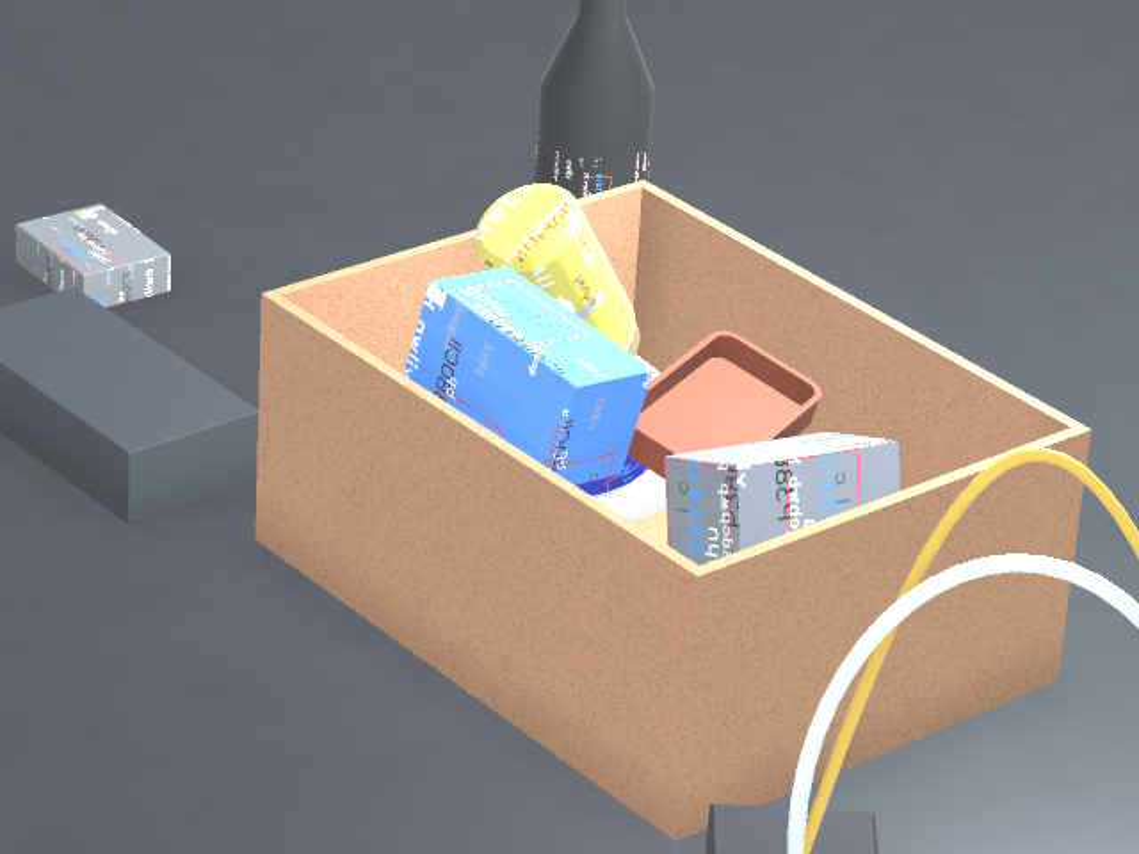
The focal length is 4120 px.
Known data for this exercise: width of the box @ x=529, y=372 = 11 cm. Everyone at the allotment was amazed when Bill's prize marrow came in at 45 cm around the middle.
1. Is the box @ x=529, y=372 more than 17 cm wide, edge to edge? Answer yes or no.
No
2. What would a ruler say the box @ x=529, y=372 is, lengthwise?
18 cm
